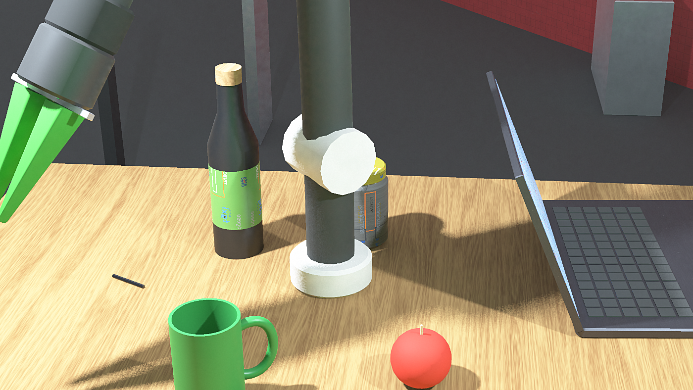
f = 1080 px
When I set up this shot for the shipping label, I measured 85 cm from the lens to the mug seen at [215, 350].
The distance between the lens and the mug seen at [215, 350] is 85 cm.
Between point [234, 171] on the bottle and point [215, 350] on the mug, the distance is 28 cm.
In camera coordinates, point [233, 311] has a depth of 88 cm.
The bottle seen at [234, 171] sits 109 cm from the camera.
